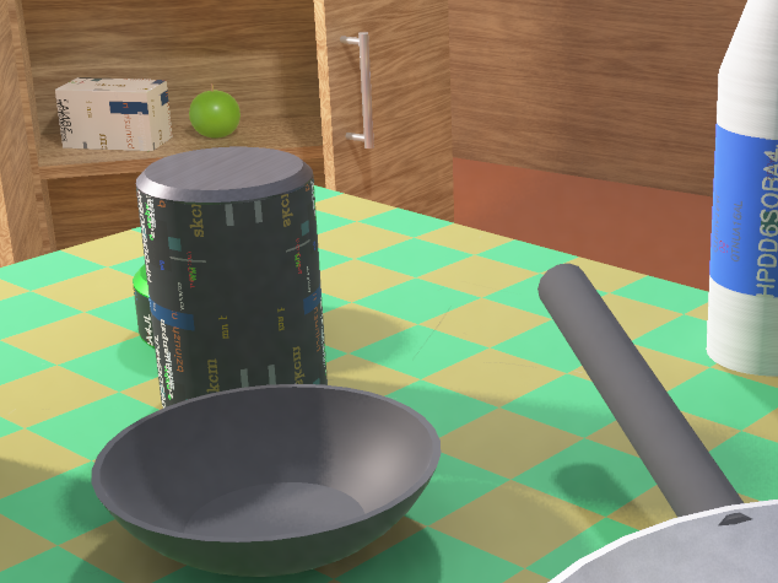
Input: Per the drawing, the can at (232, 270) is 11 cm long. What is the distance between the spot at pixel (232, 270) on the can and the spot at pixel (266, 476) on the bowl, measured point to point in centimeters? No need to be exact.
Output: 9 cm.
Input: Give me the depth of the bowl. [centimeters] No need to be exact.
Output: 61 cm.
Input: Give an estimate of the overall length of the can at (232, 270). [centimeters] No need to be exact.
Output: 11 cm.
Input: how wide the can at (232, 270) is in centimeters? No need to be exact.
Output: 7 cm.
